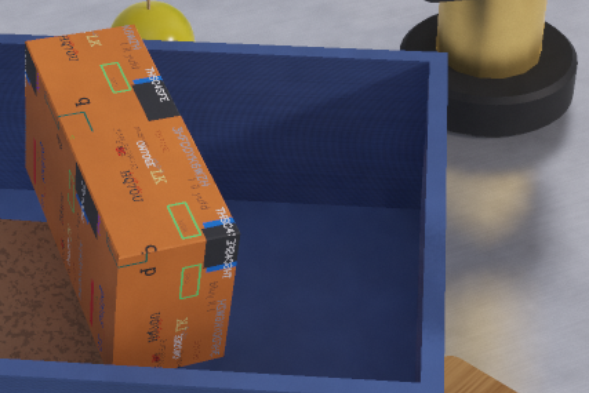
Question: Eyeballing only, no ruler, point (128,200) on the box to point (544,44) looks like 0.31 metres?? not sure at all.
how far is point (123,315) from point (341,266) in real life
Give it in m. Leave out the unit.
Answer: 0.26

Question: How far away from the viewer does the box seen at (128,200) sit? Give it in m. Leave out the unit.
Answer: 0.721

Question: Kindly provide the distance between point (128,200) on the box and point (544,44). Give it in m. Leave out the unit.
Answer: 0.477

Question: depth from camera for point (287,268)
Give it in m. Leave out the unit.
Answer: 0.958

